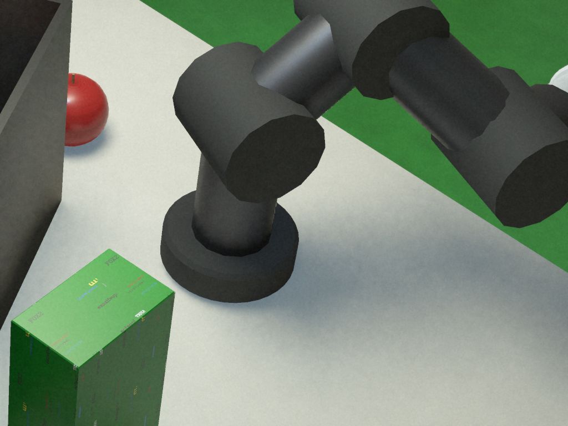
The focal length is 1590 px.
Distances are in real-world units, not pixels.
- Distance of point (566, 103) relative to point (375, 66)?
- Approximately 0.18 m.
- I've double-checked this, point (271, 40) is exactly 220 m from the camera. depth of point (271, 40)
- Roughly 3.03 m. The 220 m figure must have the wrong number or unit.
